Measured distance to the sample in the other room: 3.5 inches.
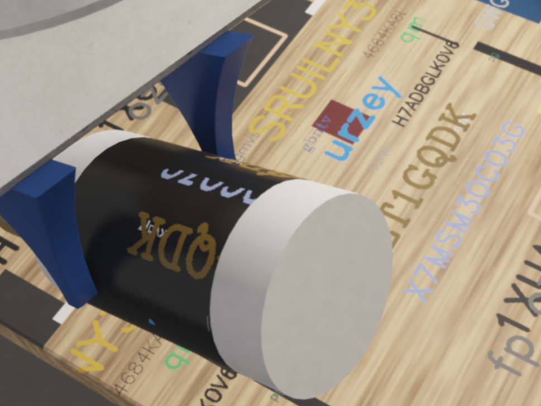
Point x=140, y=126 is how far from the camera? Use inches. 28.3
